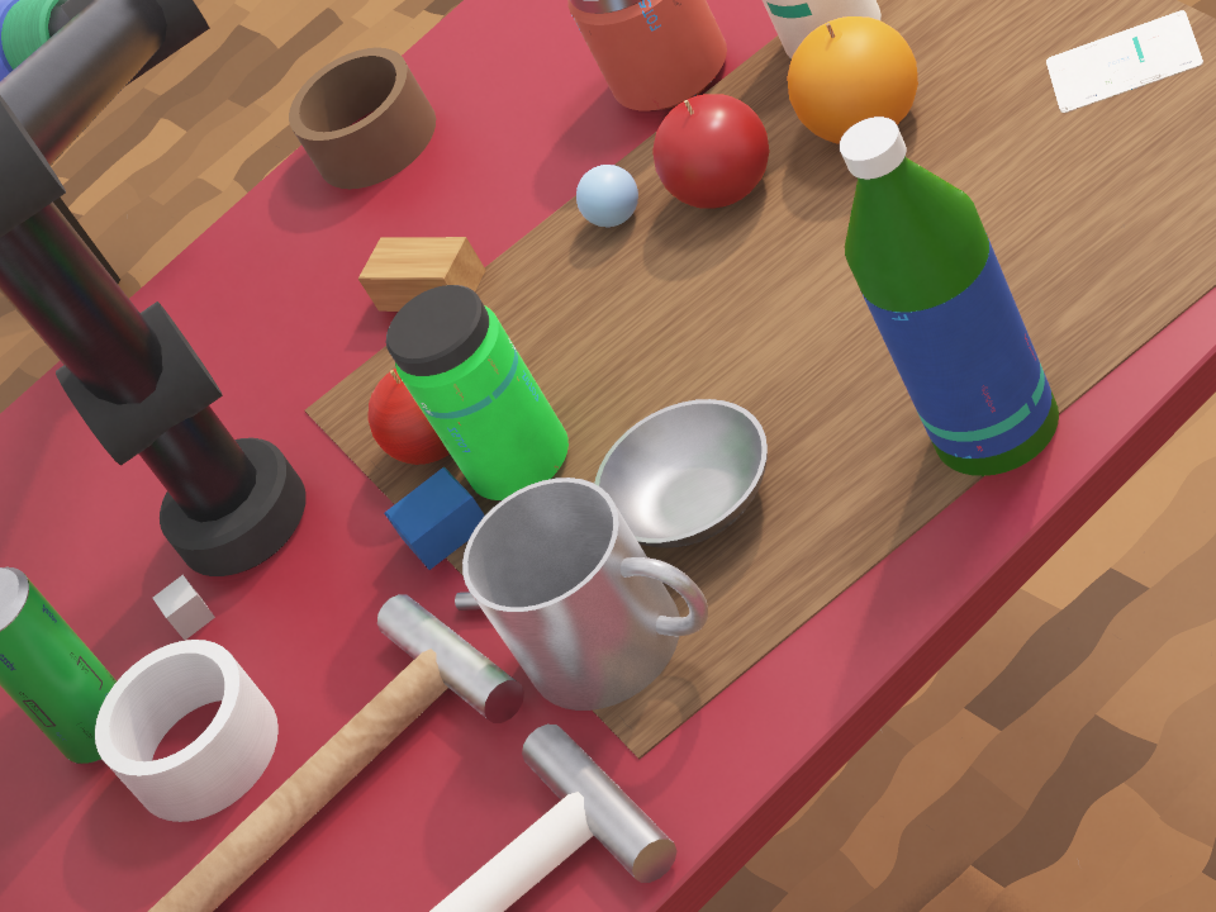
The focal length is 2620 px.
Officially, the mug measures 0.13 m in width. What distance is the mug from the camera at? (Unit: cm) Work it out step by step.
Actual size = 13.0 cm (as stated)
Edge pixels: (513, 652), (633, 536)
Apparent size = sqrt((633 - 513)^2 + (652 - 536)^2) = 167 px
Distance from the camera = focal length * actual size / apparent size = 2620 * 13.0 / 167 = 204.0 cm
